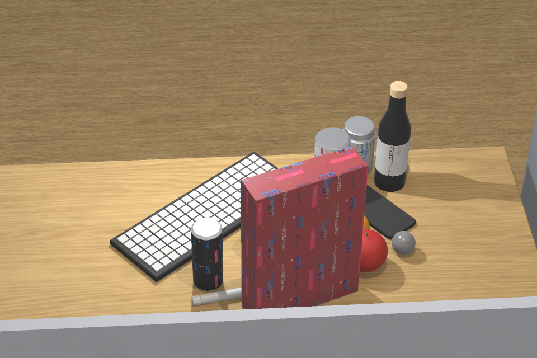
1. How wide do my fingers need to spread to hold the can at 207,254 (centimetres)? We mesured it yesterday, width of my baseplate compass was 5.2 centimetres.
around 5 centimetres
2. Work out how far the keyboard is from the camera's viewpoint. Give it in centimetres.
around 233 centimetres
